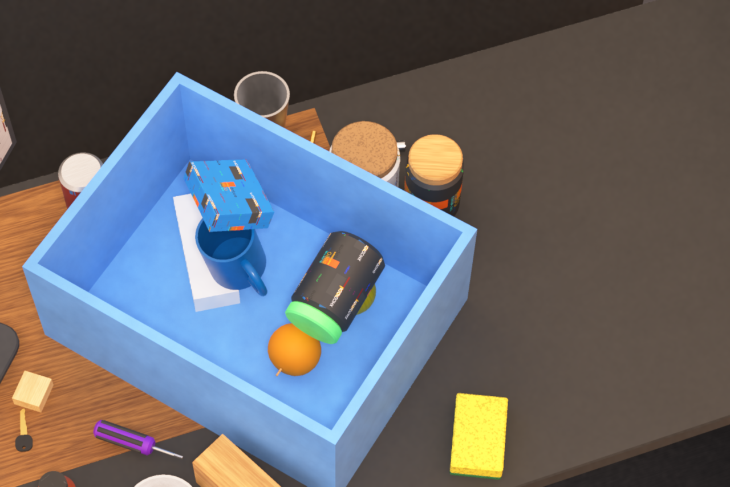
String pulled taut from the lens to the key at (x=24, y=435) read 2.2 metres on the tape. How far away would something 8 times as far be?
17.6 metres
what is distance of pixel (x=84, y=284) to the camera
2.27 metres
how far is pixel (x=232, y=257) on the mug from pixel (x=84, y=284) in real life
0.2 metres
